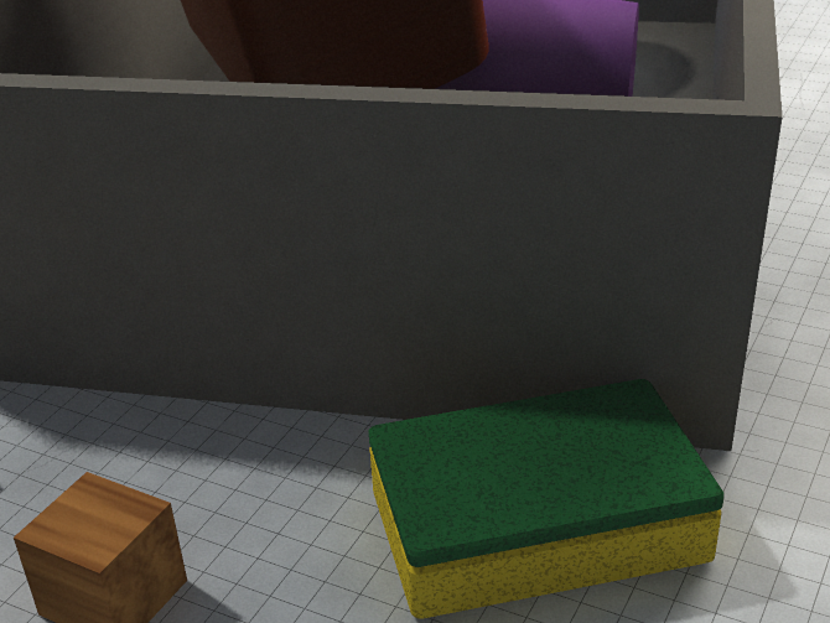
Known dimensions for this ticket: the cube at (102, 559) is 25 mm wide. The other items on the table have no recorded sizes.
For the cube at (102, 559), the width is 25 mm.
